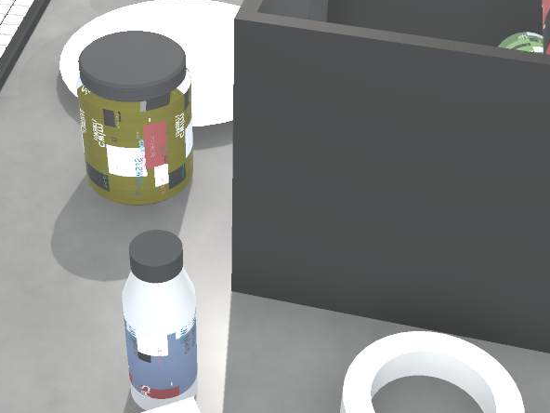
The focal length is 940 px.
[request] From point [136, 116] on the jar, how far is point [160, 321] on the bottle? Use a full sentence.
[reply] Going straight from point [136, 116] on the jar to point [160, 321] on the bottle covers 19.6 centimetres.
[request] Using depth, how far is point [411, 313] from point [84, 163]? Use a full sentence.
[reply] A straight line from point [411, 313] to point [84, 163] would be 30.4 centimetres long.
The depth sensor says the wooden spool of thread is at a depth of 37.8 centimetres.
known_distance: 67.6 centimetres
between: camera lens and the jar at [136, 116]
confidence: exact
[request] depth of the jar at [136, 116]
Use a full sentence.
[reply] The jar at [136, 116] sits 67.6 centimetres from the camera.
